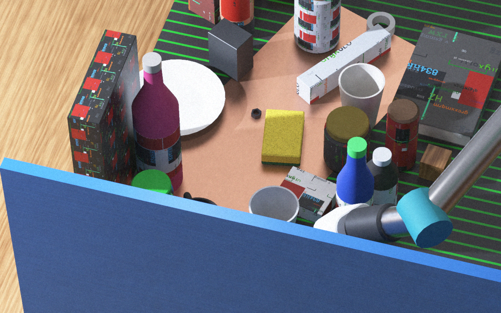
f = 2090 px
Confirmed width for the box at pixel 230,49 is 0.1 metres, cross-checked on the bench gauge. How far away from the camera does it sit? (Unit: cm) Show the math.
Real size = 10.0 cm (as stated)
Edge pixels: (208, 35), (253, 63)
Apparent size = sqrt((253 - 208)^2 + (63 - 35)^2) = 53 px
Depth = focal length * real size / apparent size = 2090 * 10.0 / 53 = 394.3 cm
